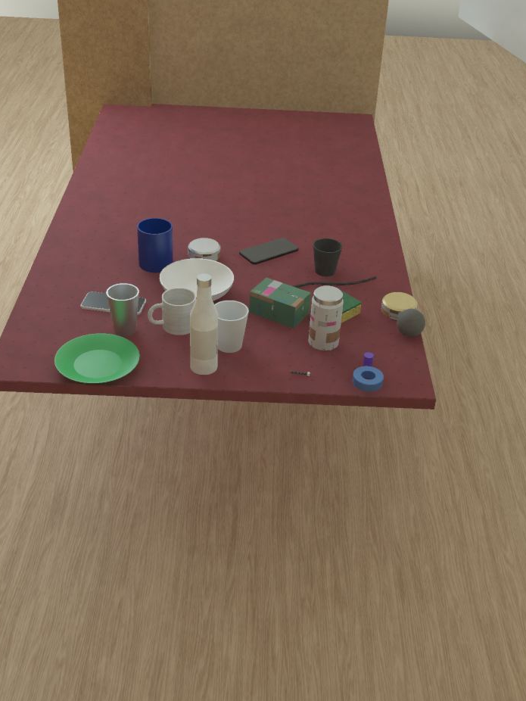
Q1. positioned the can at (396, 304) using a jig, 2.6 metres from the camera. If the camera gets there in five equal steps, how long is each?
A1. That would be 0.52 metres.

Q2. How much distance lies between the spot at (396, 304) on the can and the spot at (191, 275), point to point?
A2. It comes to 0.63 metres.

